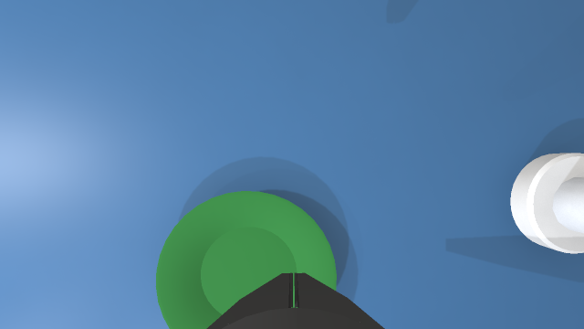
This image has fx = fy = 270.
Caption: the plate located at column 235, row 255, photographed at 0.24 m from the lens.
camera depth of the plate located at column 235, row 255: 0.24 m
